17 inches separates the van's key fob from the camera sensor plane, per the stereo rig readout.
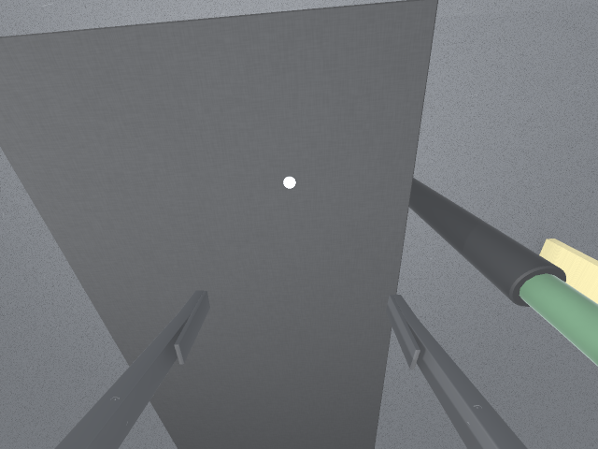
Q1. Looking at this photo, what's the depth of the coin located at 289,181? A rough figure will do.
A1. 14 inches

